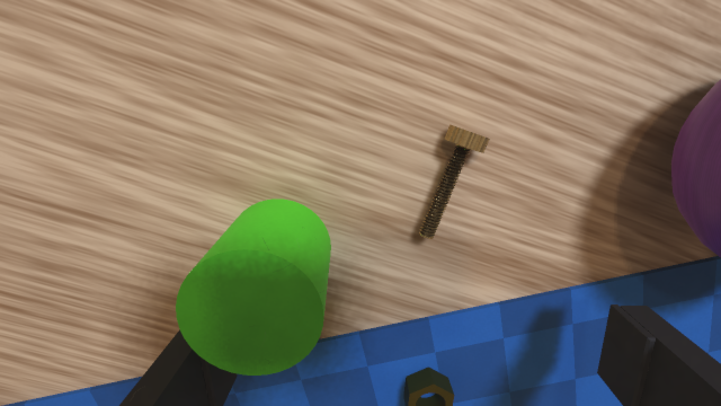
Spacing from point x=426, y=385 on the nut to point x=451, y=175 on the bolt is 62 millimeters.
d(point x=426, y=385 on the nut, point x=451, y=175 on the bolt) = 62 millimeters
